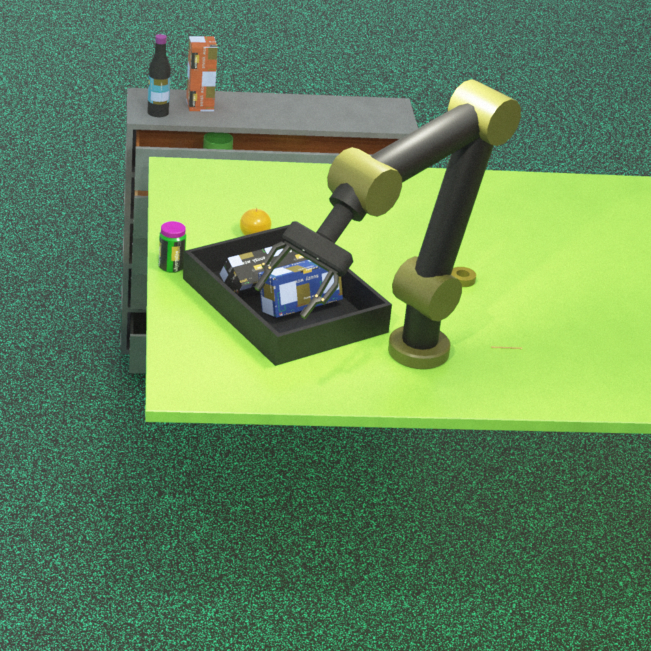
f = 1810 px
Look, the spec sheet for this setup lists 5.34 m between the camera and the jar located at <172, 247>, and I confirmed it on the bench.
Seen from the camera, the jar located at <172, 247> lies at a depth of 5.34 m.
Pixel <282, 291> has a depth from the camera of 5.18 m.
